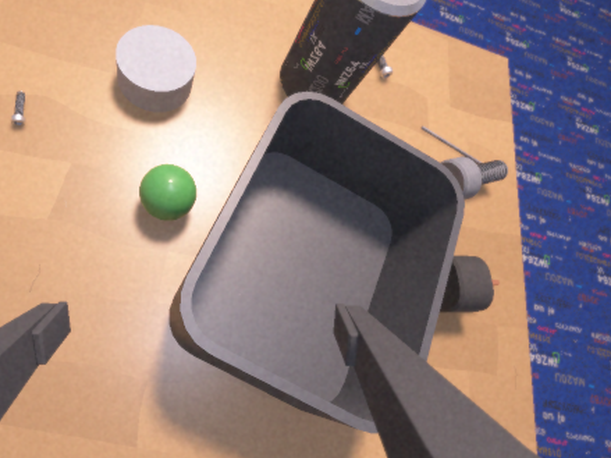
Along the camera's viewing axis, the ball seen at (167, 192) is 10 inches out.
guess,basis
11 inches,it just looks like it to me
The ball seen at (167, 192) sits 10 inches from the camera.
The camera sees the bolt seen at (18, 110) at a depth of 10.2 inches.
